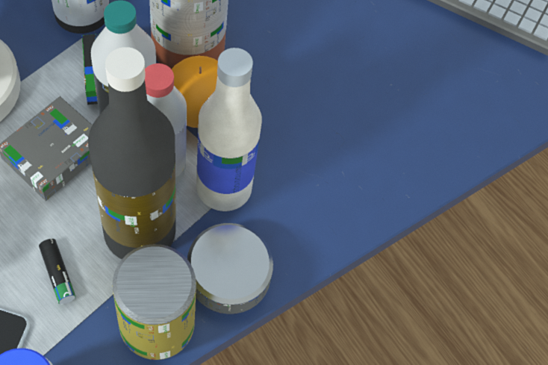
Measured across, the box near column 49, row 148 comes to 9.4 cm.
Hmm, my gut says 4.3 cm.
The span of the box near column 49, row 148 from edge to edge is 9.4 cm.
